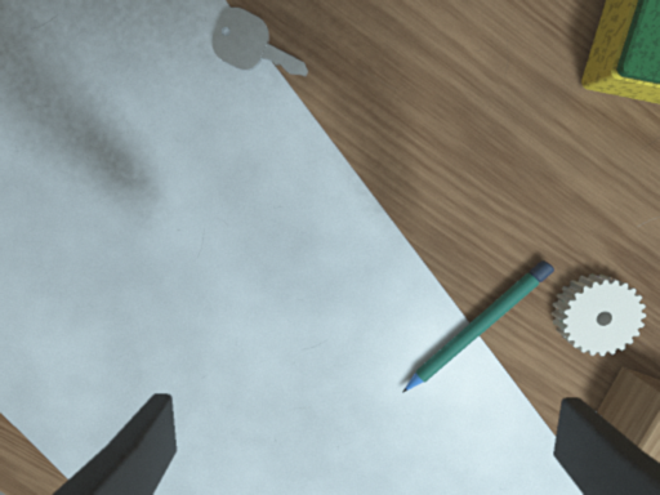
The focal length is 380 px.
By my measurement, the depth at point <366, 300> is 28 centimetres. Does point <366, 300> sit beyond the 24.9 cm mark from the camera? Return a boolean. true
